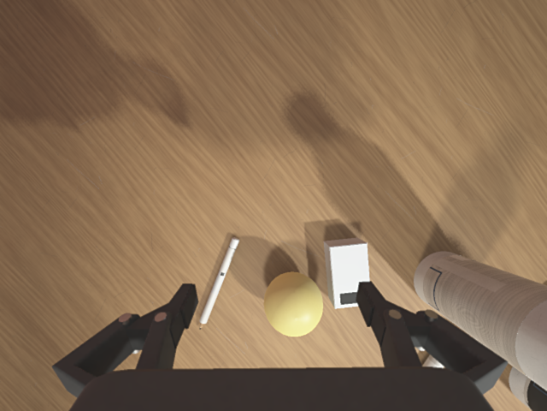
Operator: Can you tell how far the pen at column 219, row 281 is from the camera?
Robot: Roughly 237 mm
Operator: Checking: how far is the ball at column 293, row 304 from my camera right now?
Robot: Roughly 192 mm
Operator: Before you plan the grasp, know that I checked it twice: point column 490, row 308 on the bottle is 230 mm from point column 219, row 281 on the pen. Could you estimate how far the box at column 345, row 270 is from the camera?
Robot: Roughly 224 mm
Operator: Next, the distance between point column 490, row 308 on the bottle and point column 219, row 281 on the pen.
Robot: 230 mm
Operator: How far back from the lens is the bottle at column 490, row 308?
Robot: Roughly 167 mm
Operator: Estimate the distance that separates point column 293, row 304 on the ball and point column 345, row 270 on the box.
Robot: Roughly 65 mm
